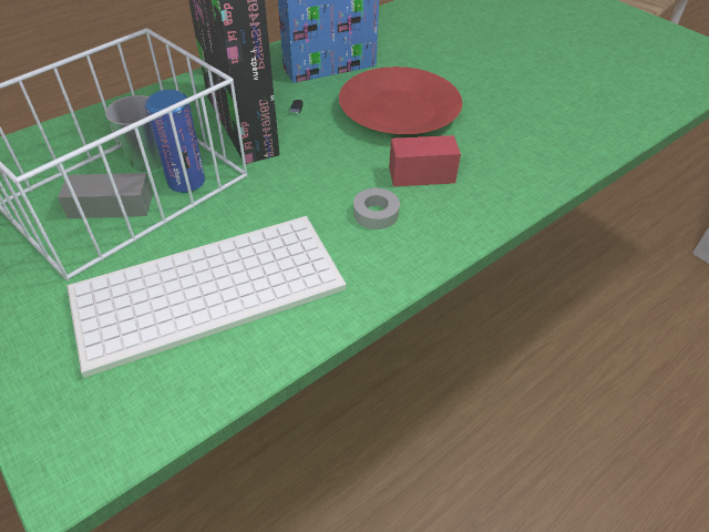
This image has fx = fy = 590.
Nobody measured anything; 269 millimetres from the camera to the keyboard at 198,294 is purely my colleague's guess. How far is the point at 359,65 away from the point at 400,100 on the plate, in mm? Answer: 125 millimetres
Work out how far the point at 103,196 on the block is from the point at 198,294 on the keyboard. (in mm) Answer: 207 millimetres
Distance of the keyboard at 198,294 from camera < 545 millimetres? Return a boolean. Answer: false
